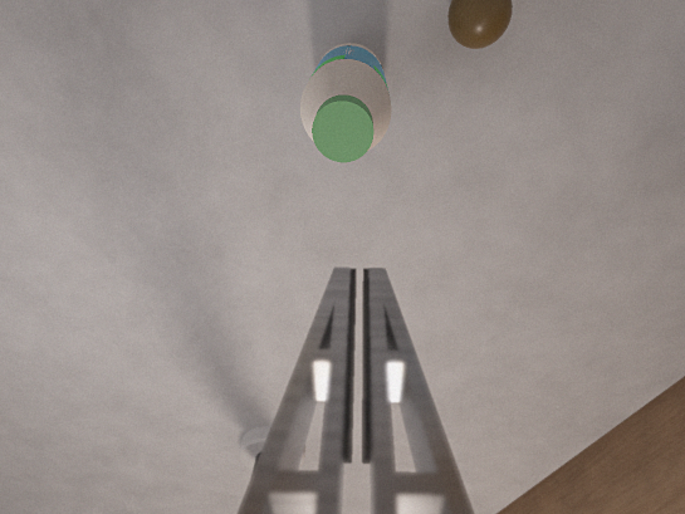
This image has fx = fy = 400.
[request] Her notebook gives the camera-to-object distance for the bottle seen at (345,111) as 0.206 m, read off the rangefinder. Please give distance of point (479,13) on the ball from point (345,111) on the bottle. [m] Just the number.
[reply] 0.135
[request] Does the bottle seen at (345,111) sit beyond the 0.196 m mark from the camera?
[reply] yes
